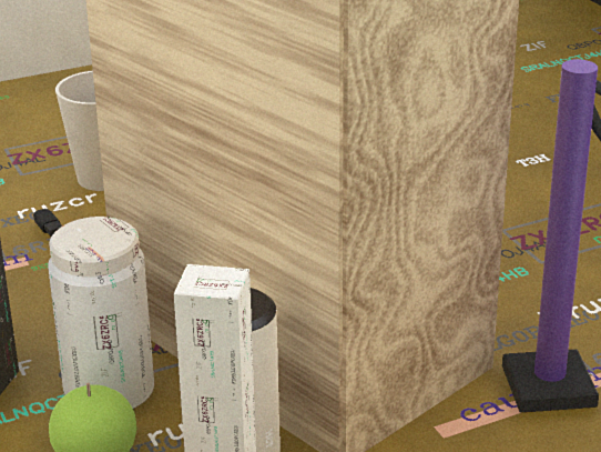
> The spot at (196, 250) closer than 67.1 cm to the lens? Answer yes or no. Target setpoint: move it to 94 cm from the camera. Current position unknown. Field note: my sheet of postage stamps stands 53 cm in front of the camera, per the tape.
no
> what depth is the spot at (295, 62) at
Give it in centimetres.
82.5
